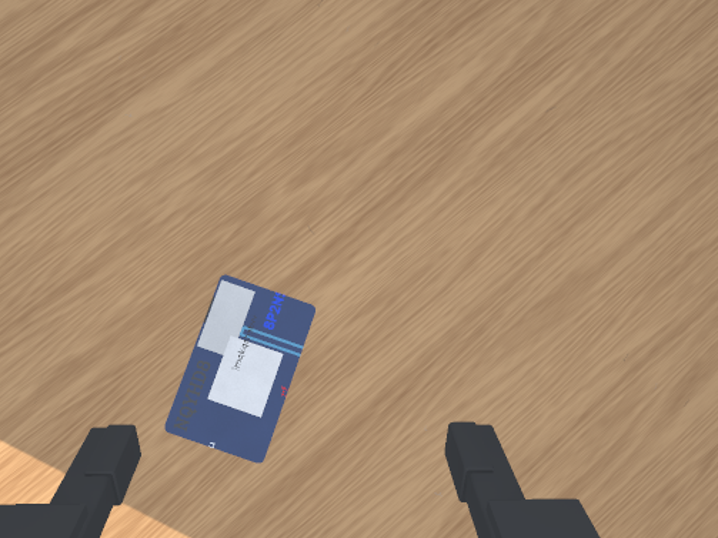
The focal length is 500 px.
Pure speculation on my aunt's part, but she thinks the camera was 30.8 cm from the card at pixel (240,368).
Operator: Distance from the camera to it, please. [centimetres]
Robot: 25.6 cm
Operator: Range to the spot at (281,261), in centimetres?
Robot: 26.7 cm
